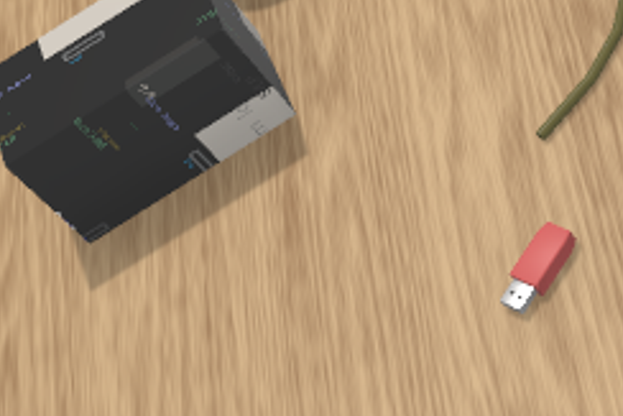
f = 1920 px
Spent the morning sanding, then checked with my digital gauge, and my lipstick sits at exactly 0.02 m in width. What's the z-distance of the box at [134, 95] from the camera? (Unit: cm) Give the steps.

Real size ≈ 13.7 cm
Edges: (13, 173), (250, 23)
Apparent size = √((250 − 13)² + (173 − 23)²) = 280 px
Distance from the camera = focal length × real size / apparent size = 1920 × 13.7 / 280 = 93.9 cm
